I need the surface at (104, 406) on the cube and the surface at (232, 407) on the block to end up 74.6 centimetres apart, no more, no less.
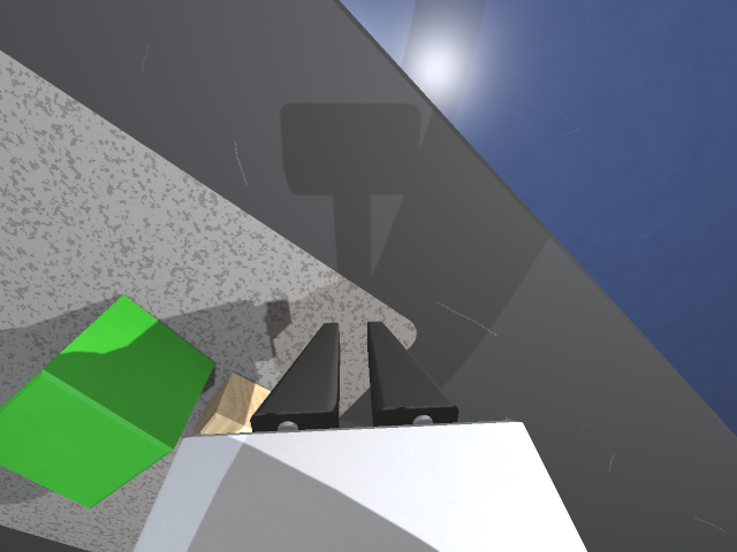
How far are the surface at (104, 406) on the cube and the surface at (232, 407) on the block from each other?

5.9 centimetres

